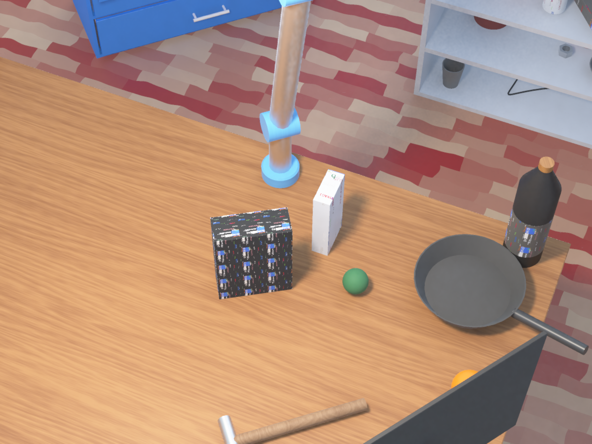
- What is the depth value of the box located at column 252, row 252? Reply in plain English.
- The distance from the camera to the box located at column 252, row 252 is 2.34 meters.
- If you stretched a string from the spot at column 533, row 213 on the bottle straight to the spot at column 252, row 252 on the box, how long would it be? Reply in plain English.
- The segment joining the spot at column 533, row 213 on the bottle and the spot at column 252, row 252 on the box has a length of 0.58 meters.
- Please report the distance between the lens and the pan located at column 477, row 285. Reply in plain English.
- Measured from the camera, the pan located at column 477, row 285 is 2.48 meters away.
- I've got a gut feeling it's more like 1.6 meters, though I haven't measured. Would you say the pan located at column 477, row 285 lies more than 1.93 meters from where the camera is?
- yes
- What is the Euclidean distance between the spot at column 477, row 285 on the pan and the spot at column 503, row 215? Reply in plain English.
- Measured point to point, the spot at column 477, row 285 on the pan and the spot at column 503, row 215 are 0.93 meters apart.
